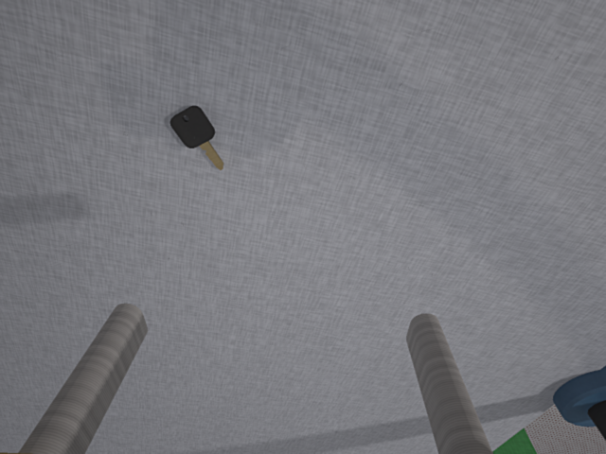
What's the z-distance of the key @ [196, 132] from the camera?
0.212 m
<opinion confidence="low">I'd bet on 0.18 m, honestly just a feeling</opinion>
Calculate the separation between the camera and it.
0.212 m
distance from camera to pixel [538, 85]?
0.199 m
